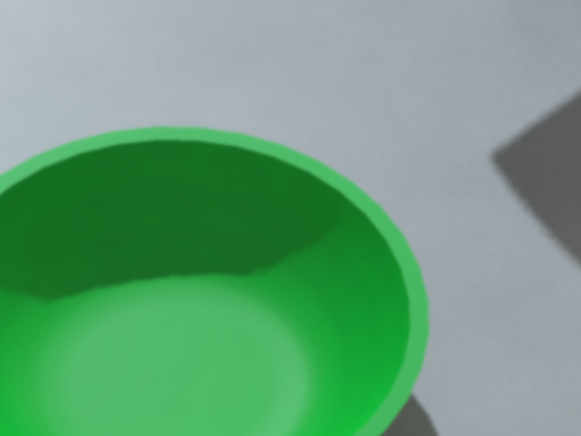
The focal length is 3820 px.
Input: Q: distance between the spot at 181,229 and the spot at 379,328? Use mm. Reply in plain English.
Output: The segment joining the spot at 181,229 and the spot at 379,328 has a length of 41 mm.
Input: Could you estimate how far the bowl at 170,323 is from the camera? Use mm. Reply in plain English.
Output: Seen from the camera, the bowl at 170,323 lies at a depth of 621 mm.
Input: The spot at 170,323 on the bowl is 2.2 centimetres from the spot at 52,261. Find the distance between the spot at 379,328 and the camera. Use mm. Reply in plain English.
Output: The spot at 379,328 is at a depth of 610 mm.
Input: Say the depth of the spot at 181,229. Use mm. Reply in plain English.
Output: Along the camera's viewing axis, the spot at 181,229 is 630 mm out.
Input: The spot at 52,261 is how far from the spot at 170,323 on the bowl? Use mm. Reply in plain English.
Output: The spot at 170,323 on the bowl and the spot at 52,261 are 22 mm apart.
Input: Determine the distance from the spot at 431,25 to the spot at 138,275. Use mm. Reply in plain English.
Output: As the crow flies, the spot at 431,25 to the spot at 138,275 is 81 mm.
